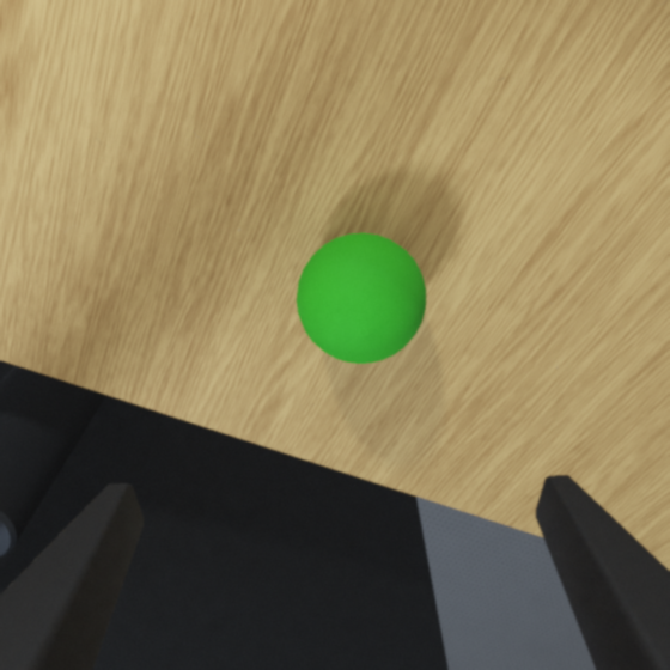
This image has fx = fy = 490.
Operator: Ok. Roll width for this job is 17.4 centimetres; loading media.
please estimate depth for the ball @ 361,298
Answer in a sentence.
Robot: The range from the camera to the ball @ 361,298 is 21.9 centimetres.
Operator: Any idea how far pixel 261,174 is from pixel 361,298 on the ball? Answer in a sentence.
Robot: As the crow flies, pixel 361,298 on the ball to pixel 261,174 is 8.9 centimetres.
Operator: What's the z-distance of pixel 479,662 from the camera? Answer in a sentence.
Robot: The depth at pixel 479,662 is 200.7 centimetres.
